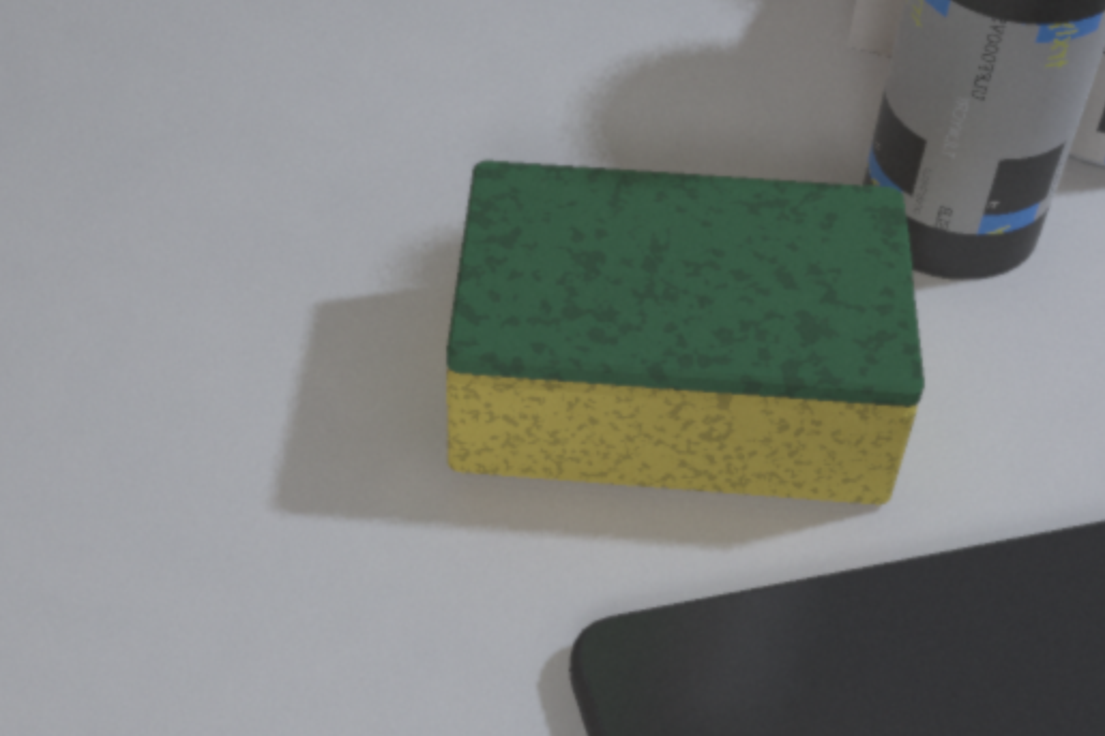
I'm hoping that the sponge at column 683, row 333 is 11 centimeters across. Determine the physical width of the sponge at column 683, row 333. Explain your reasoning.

Depth ≈ 34.5 cm
Edge pixels: (453, 313), (920, 349)
Size in the image = sqrt((920 - 453)^2 + (349 - 313)^2) = 468 px
Focal length ≈ 1710 px
Real size = depth * size in the image / focal length = 34.5 * 468 / 1710 = 9.4 cm
